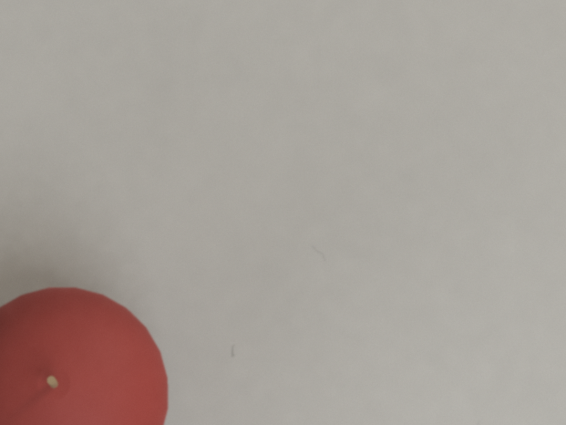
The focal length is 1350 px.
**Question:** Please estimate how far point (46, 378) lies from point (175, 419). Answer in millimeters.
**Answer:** Around 79 mm.

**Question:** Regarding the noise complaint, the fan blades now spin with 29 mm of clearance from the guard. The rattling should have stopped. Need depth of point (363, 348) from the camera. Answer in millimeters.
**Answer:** Around 498 mm.

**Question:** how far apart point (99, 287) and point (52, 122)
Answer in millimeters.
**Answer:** Around 67 mm.

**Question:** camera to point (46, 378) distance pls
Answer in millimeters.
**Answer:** Around 419 mm.

